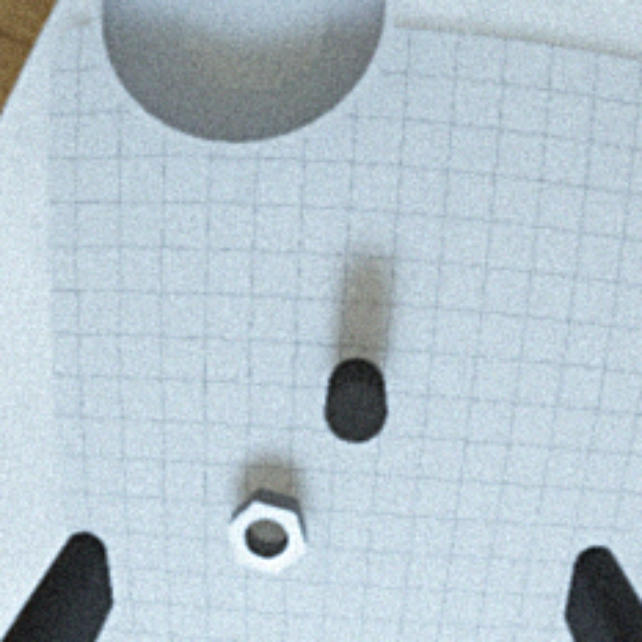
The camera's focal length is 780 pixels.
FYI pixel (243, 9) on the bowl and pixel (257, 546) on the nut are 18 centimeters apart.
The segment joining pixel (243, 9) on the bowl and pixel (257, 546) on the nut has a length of 18 centimeters.
